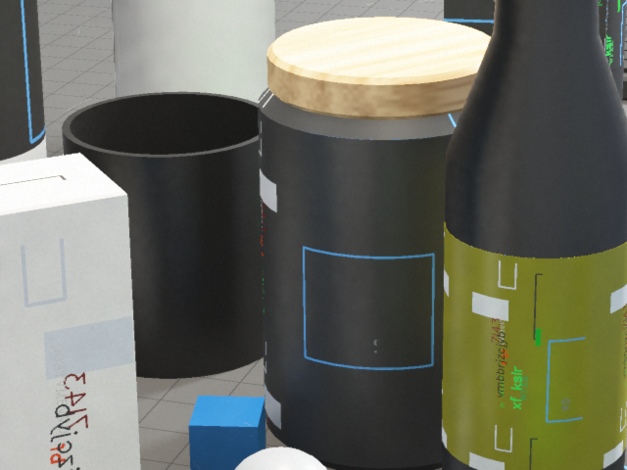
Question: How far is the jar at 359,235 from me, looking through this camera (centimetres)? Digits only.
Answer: 68.2

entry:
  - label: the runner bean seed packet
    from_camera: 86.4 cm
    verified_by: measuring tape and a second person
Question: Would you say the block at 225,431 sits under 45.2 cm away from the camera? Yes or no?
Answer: No.

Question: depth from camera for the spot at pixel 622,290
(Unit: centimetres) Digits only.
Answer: 62.1

